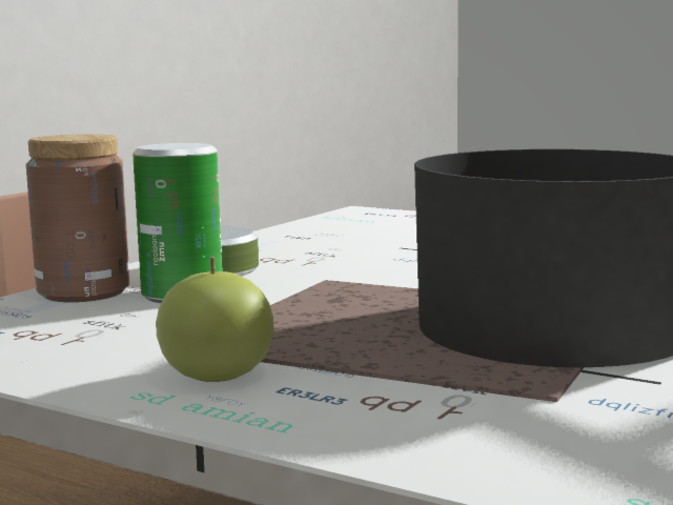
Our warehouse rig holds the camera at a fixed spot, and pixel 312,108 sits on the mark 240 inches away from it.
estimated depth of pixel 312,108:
240 inches
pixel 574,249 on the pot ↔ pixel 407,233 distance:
23.8 inches
